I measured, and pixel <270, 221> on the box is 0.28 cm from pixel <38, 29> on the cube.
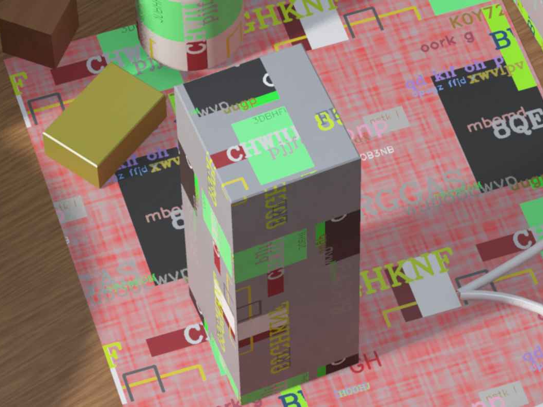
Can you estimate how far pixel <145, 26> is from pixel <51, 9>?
Around 0.05 m.
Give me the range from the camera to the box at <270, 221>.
Around 1.49 m.
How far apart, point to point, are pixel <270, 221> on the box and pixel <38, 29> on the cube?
Roughly 0.28 m. The 0.28 cm figure must have the wrong number or unit.
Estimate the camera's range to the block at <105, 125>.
Around 1.7 m.
